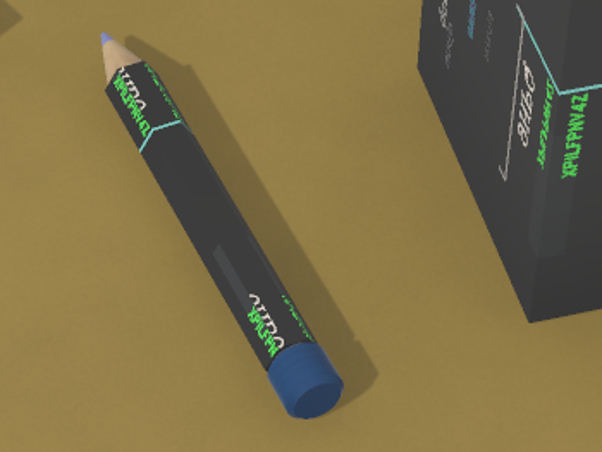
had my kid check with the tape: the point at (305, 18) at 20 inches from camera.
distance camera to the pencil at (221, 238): 18 inches.
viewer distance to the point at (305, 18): 20 inches.
